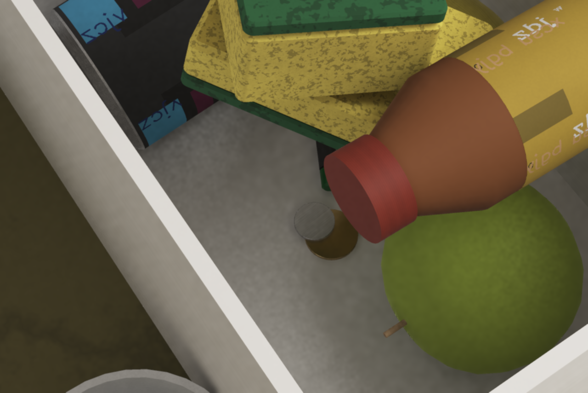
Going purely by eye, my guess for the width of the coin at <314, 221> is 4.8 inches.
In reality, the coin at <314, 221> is 0.7 inches wide.
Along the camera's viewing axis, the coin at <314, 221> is 20.6 inches out.
